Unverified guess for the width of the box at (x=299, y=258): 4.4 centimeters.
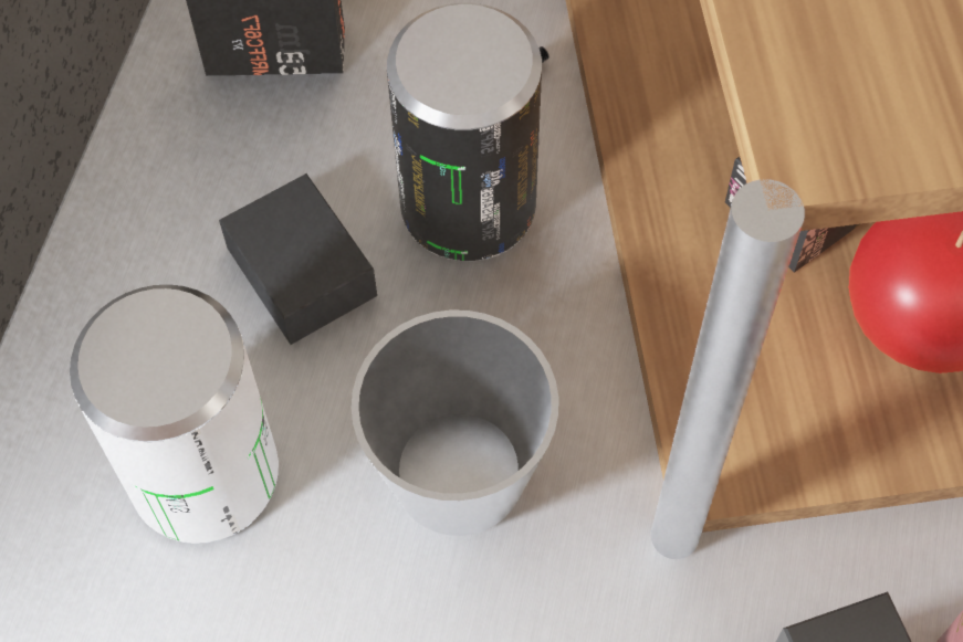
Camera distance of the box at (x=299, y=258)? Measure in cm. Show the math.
Physical size ≈ 5.0 cm
Edge pixels: (253, 287), (344, 227)
Apparent size = sqrt((344 - 253)^2 + (287 - 227)^2) = 109 px
Focal length ≈ 1600 px
Distance from the camera = focal length * physical size / apparent size = 1600 * 5.0 / 109 = 73.4 cm
